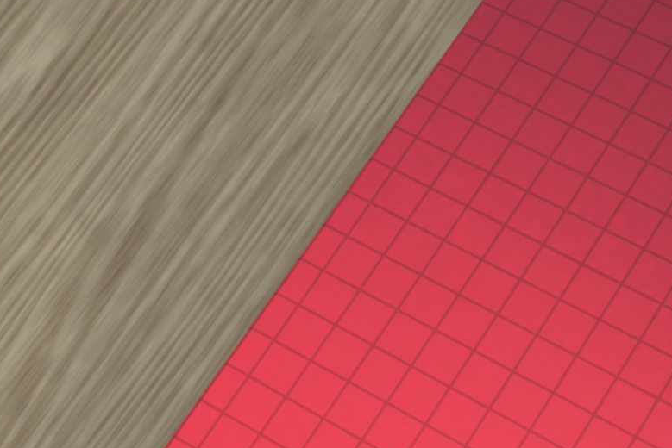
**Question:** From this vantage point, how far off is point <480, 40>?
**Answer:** 70.7 centimeters

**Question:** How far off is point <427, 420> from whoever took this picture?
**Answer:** 63.5 centimeters

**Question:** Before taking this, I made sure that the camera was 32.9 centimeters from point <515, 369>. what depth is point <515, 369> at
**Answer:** 32.9 centimeters

